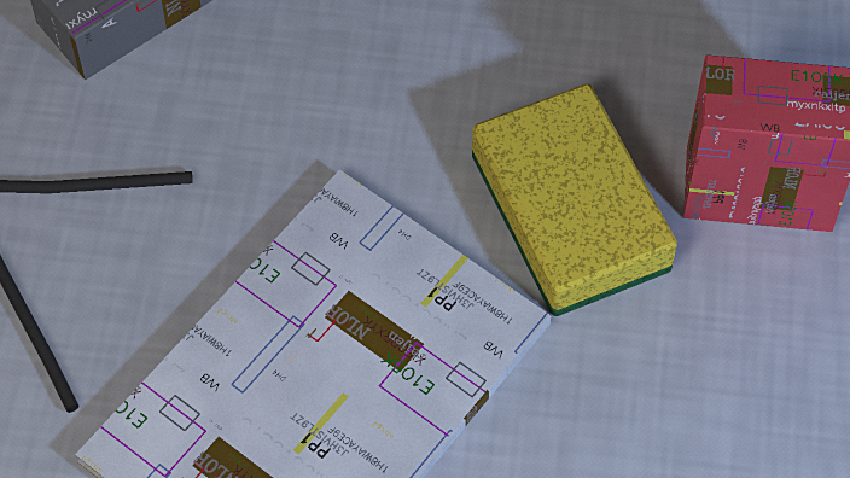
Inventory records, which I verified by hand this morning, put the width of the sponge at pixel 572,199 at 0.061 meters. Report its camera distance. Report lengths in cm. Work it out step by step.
True size ≈ 6.1 cm, as given
Endpoints: (509, 230), (635, 167)
Size in pixels = √((635 − 509)² + (230 − 167)²) = 141 px
Focal length ≈ 2140 px
Distance = focal length × true size ÷ size in pixels = 2140 × 6.1 ÷ 141 = 92.6 cm
